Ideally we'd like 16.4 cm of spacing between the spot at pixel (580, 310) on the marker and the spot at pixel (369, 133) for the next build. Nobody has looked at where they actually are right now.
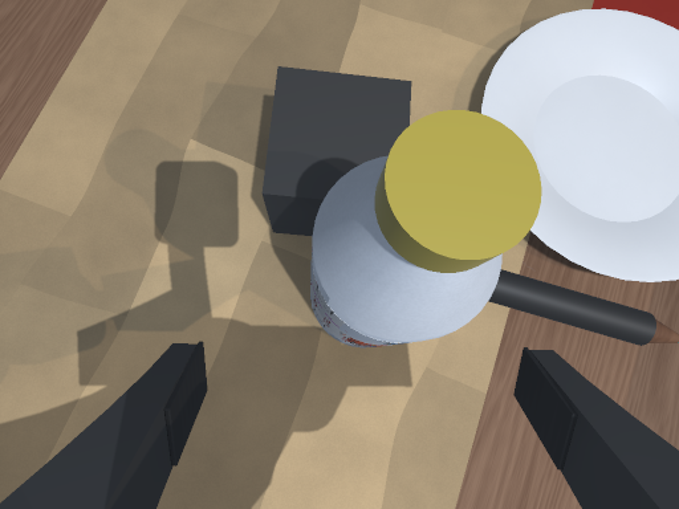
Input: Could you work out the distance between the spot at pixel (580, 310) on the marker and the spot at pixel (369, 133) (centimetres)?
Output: 13.7
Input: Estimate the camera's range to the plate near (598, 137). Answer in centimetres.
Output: 26
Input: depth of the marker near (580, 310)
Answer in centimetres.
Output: 22.2
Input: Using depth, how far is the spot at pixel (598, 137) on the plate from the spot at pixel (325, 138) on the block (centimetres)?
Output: 17.4
